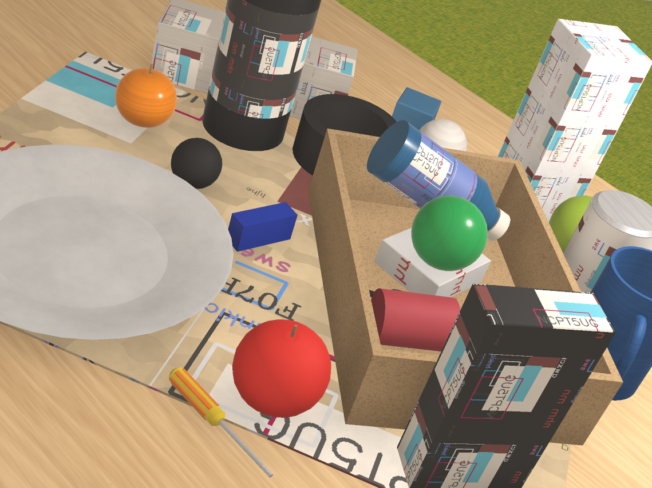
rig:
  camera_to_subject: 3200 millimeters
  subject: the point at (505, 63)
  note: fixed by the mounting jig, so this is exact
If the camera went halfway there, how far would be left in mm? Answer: 1600 millimeters
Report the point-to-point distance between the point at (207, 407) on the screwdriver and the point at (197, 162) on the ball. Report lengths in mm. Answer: 274 millimeters
